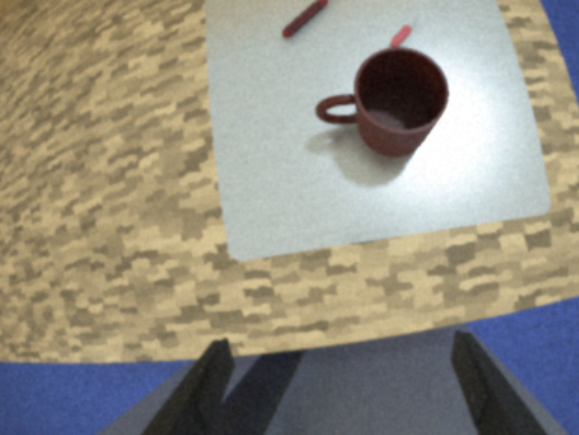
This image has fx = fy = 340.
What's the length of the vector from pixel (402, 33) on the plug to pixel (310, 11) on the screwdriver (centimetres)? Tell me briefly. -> ~11 cm
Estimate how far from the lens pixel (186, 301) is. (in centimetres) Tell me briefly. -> Depth: 39 cm.
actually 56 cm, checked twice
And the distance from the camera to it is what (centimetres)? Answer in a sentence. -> The camera is 56 cm from pixel (186, 301).
